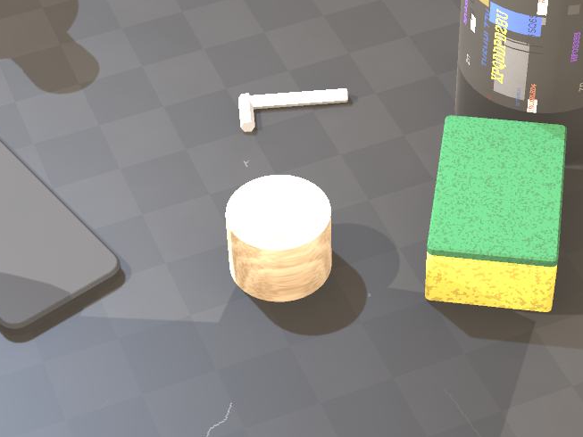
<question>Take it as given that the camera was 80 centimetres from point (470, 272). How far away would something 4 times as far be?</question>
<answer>320 centimetres</answer>
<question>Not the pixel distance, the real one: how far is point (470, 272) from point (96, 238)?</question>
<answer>19.4 centimetres</answer>
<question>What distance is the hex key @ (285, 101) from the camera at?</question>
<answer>92.1 centimetres</answer>
